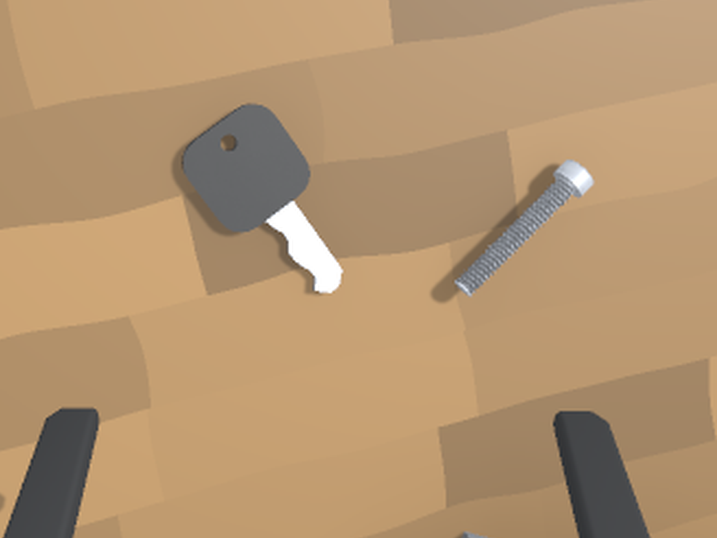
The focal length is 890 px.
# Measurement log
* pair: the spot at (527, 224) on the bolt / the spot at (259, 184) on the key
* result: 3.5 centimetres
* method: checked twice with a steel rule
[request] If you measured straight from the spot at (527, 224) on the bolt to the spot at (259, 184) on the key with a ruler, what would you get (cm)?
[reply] 3.5 centimetres
